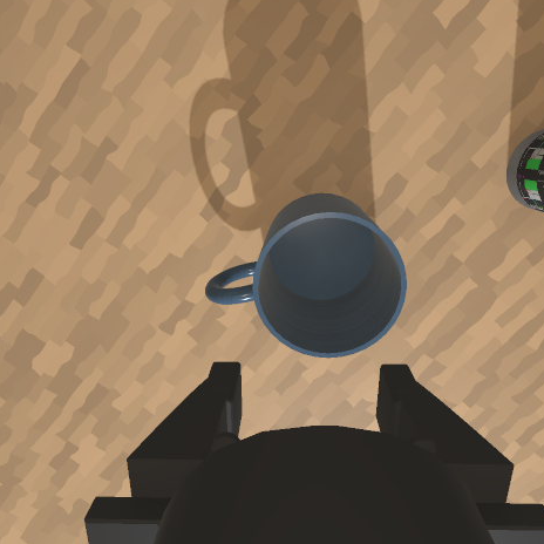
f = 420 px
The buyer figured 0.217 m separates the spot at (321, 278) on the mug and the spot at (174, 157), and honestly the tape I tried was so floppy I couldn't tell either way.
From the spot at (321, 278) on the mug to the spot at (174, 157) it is 0.14 m.
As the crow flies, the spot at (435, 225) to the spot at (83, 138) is 0.264 m.
